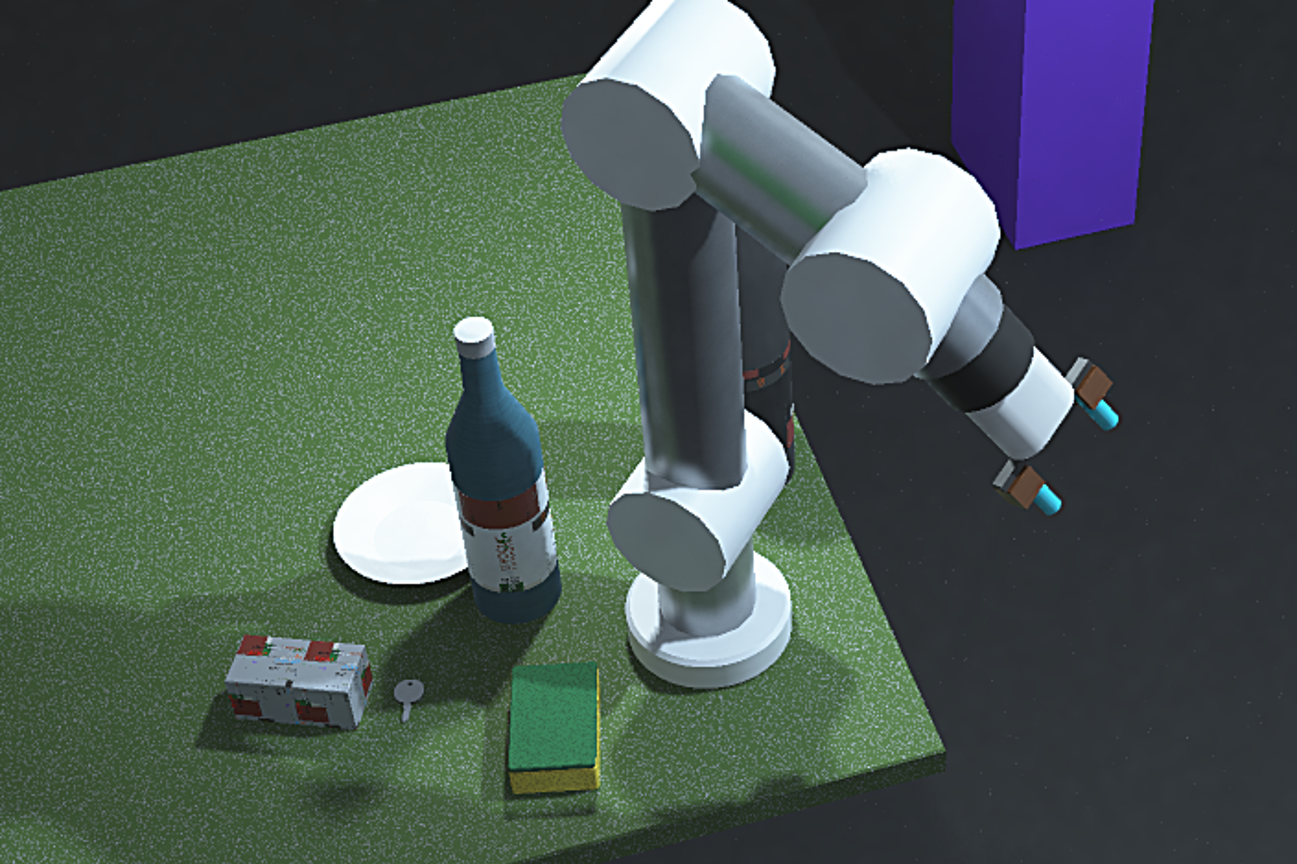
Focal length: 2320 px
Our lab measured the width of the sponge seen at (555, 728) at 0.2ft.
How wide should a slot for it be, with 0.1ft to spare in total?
0.3ft.
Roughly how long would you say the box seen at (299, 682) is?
~0.3ft.
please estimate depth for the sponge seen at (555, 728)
~5.2ft.
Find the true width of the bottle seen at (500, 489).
~0.2ft.
